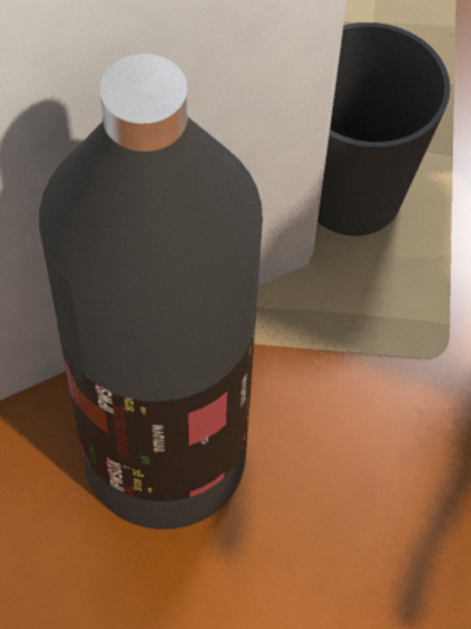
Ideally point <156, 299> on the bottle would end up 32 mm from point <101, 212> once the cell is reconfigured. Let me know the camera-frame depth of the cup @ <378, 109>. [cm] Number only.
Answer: 81.2
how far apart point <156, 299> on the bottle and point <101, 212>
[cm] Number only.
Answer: 4
